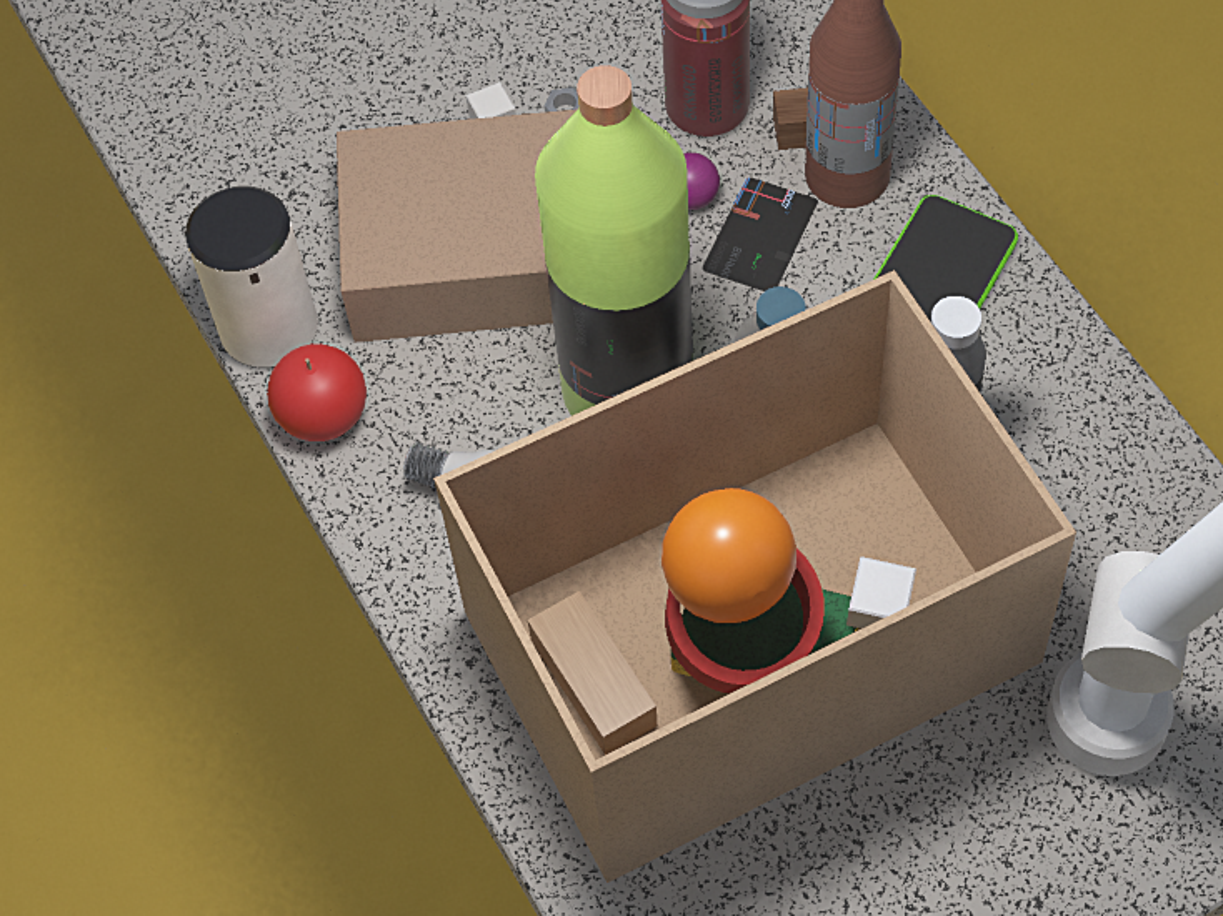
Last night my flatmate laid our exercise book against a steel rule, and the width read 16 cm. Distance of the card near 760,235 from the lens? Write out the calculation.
Physical size ≈ 5.2 cm
Edge pixels: (727, 219), (793, 250)
Size in pixels = √((793 − 727)² + (250 − 219)²) = 73 px
Focal length ≈ 2320 px
Distance = focal length × physical size / size in pixels = 2320 × 5.2 / 73 = 165.3 cm
